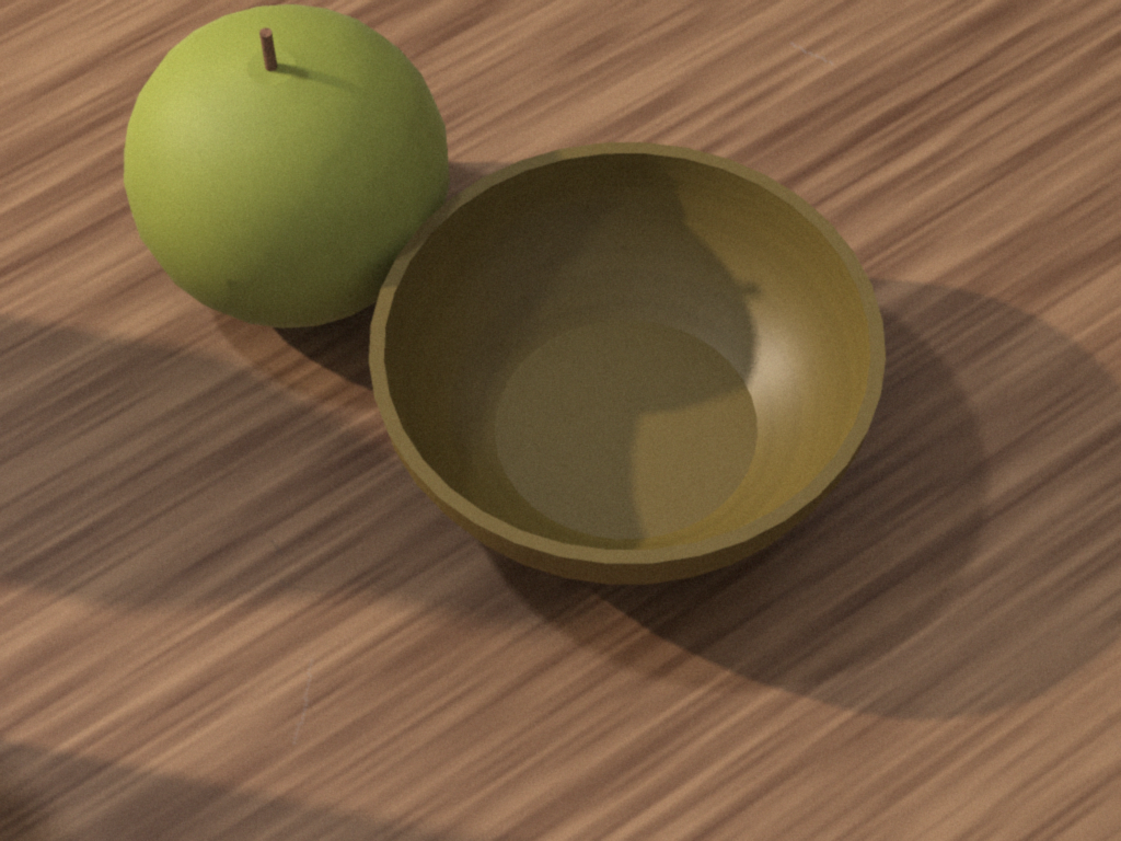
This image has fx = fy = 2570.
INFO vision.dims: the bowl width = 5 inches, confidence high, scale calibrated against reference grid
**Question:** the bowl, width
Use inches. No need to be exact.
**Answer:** 5 inches

